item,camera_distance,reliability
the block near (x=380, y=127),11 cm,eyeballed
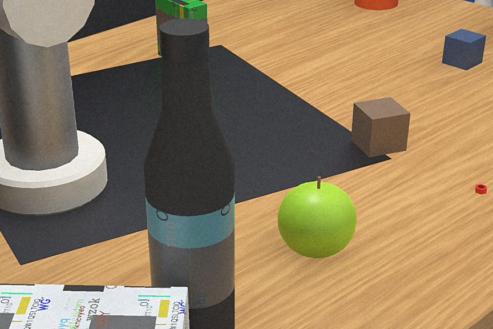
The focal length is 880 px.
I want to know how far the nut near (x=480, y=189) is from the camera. Approximately 80.5 cm.
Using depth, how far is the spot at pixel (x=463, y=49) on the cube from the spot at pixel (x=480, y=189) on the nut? Approximately 30 cm.
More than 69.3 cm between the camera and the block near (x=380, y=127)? Yes.
